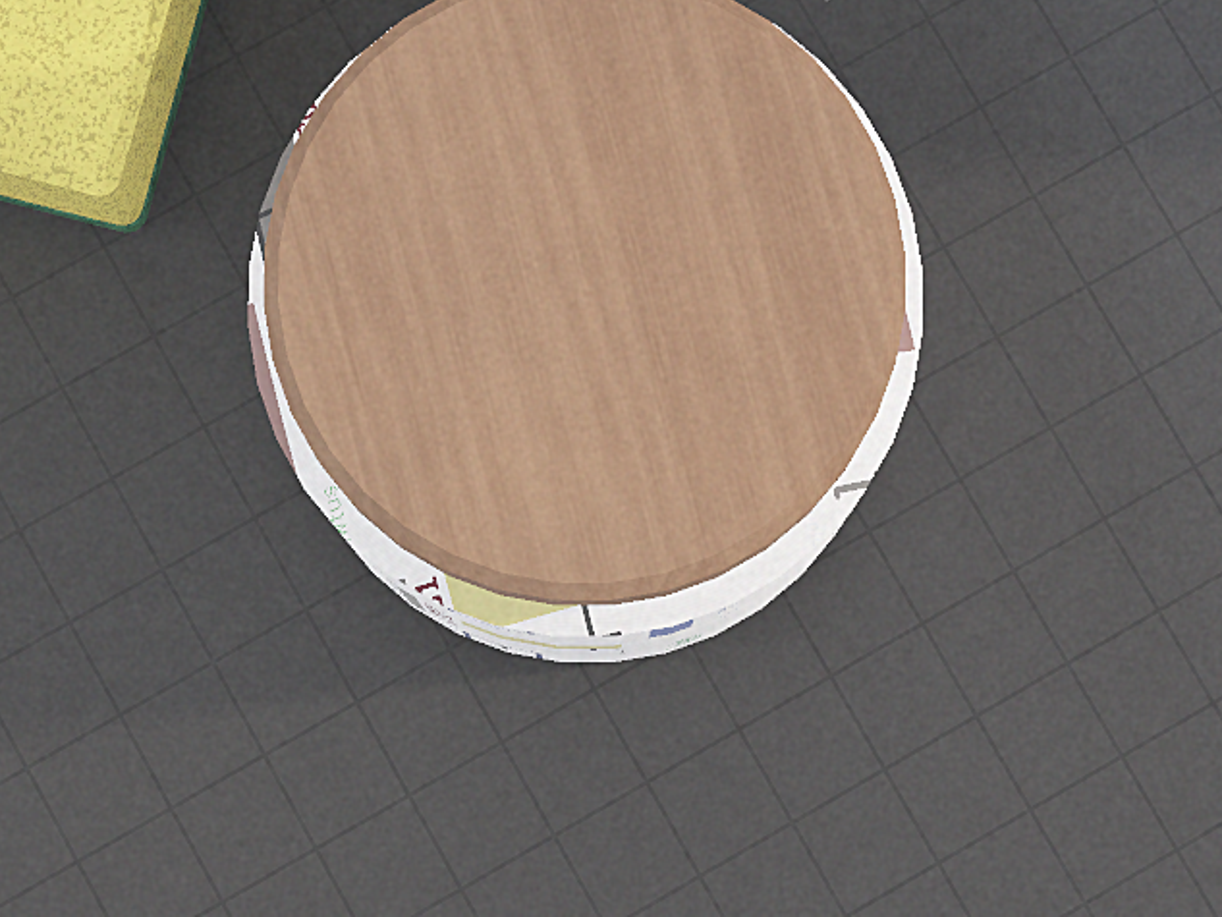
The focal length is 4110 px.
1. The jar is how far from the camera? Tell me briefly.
Roughly 51 cm.
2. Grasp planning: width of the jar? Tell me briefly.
Maybe 8.6 cm.
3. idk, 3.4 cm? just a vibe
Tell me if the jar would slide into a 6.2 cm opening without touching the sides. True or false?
False.
